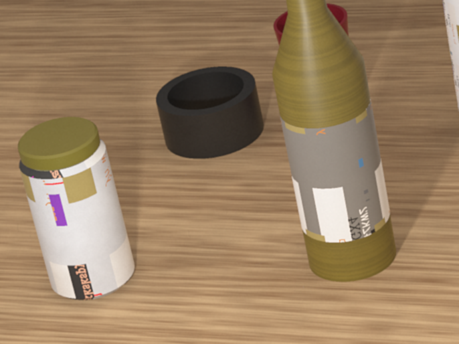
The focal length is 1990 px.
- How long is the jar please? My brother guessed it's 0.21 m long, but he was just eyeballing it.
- 0.16 m or so.
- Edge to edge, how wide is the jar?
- Close to 0.08 m.
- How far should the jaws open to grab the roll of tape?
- It's about 0.1 m across.
